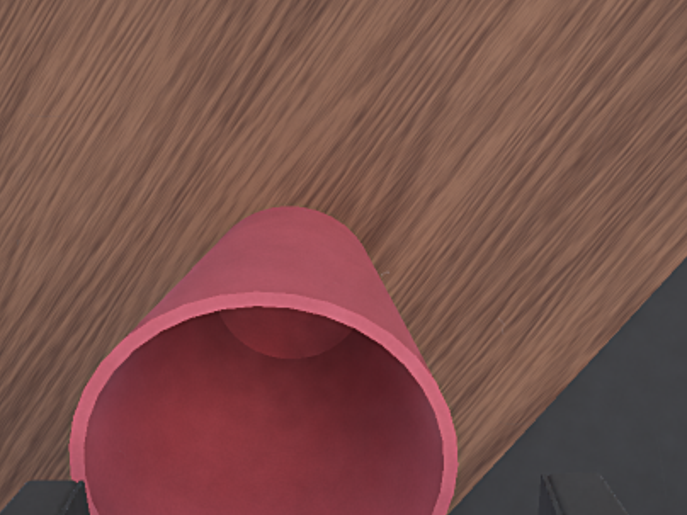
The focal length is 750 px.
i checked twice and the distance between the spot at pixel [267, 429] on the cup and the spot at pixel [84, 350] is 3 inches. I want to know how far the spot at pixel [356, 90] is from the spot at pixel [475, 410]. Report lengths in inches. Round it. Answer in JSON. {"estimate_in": 5}
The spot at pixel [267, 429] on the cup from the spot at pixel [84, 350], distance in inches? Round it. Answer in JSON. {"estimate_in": 3}
